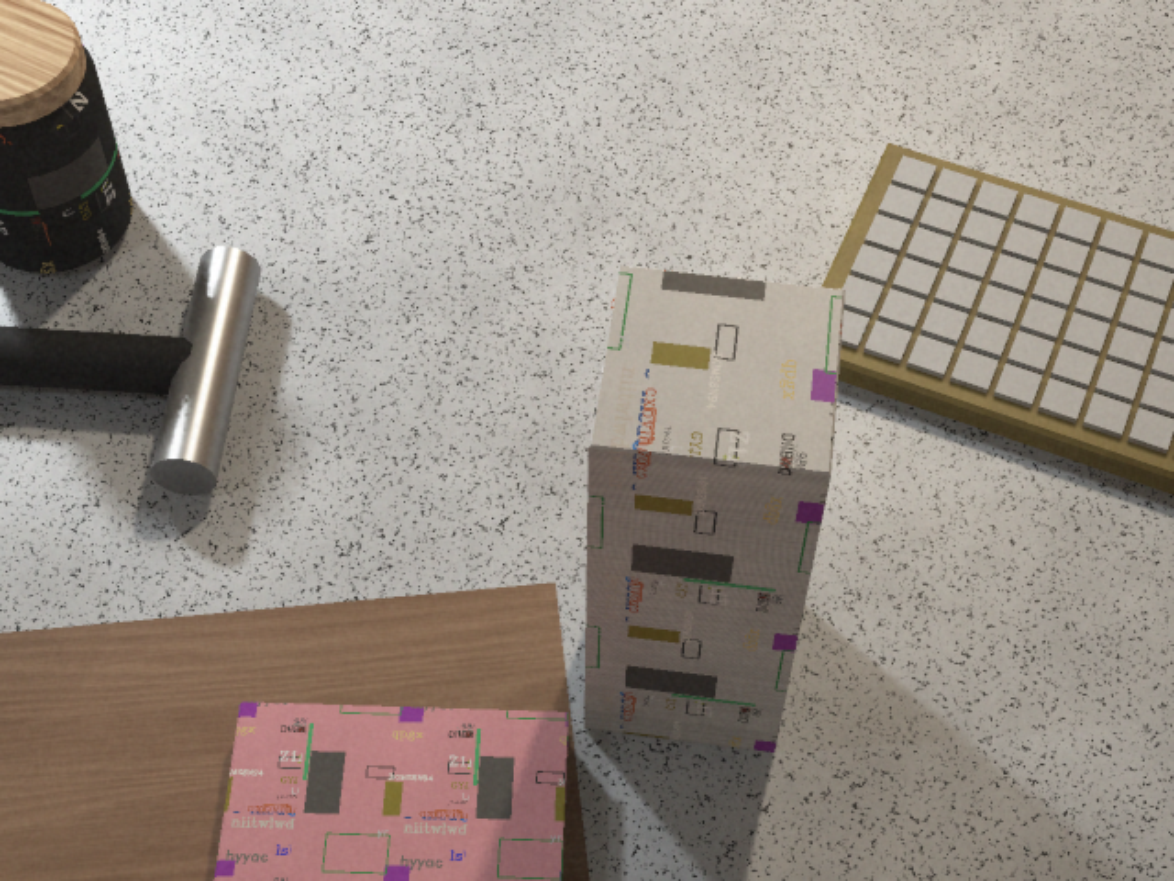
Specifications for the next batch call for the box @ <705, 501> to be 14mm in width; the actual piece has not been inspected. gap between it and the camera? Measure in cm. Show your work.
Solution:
Real size ~ 7.2 cm
Opposite edges: (587, 496), (820, 522)
Size in the image = sqrt((820 - 587)**2 + (522 - 496)**2) = 234 px
Focal length ~ 1930 px
Distance from the camera = focal length * real size / size in the image = 1930 * 7.2 / 234 = 59.4 cm
